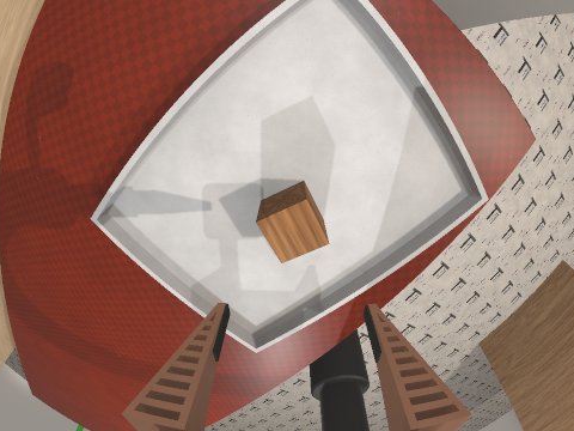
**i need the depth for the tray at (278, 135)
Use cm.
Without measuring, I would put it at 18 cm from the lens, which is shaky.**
21.9 cm.

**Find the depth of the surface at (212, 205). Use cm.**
24.6 cm.

